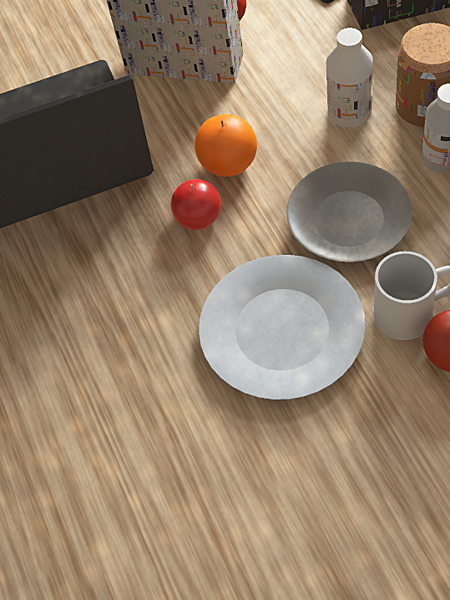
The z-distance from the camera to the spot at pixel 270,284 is 1.128 m.
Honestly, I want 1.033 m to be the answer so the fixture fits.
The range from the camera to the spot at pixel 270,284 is 1.128 m.
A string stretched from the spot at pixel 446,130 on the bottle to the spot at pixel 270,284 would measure 0.273 m.
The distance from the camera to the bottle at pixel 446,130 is 1.127 m.
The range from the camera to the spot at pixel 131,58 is 1.312 m.
